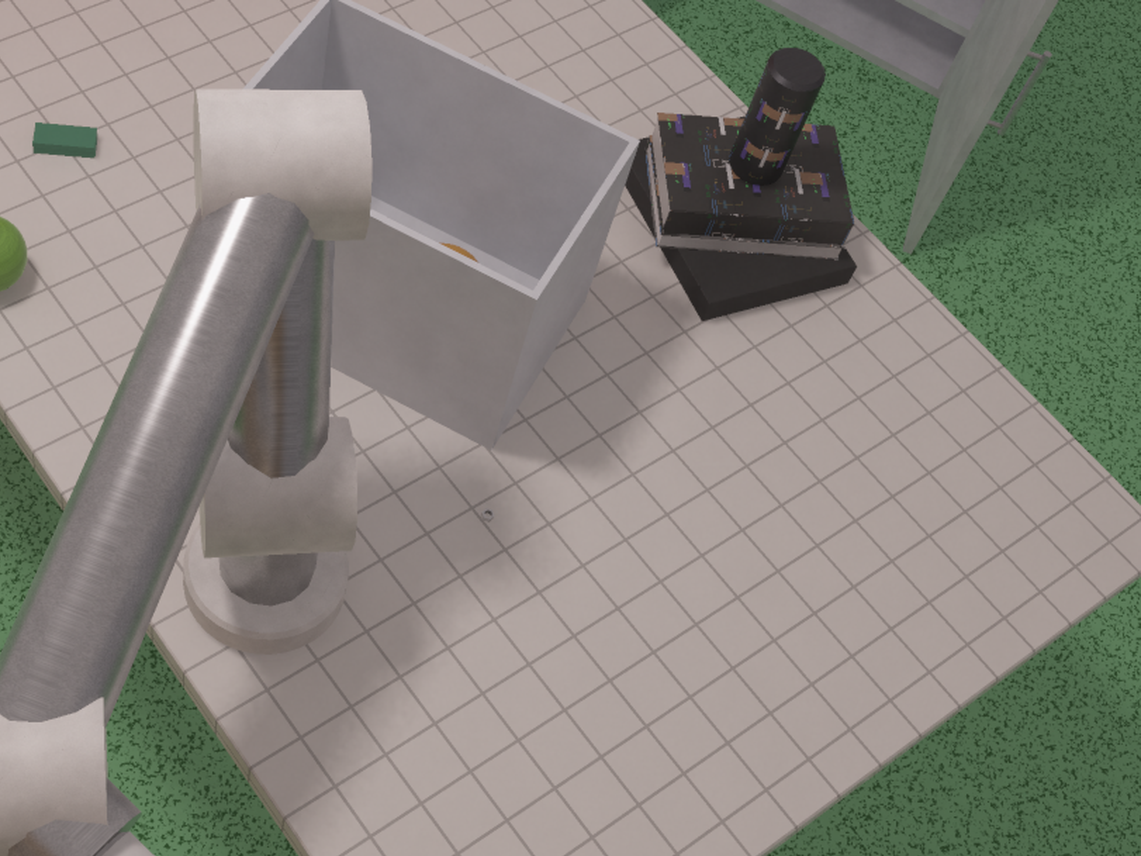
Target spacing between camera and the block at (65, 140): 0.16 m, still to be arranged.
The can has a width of 0.05 m.
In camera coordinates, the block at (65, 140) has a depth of 1.61 m.
